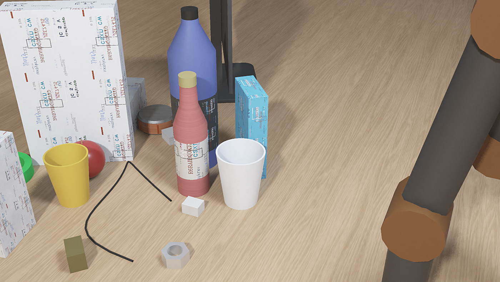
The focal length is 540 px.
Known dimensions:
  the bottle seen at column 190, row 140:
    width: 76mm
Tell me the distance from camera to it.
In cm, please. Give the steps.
Real span = 7.6 cm, as given
Opposite edges: (173, 135), (207, 133)
Span in the image = √((207 - 173)² + (135 - 133)²) = 34 px
Distance = focal length × real span / span in the image = 540 × 7.6 / 34 = 120.7 cm
